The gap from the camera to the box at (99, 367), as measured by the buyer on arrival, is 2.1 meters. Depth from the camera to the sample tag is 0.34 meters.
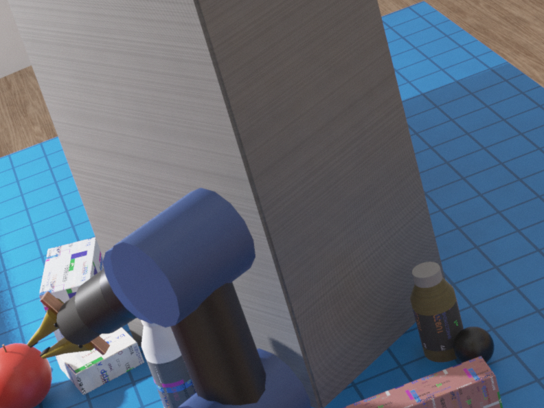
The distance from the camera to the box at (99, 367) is 2.1 meters.
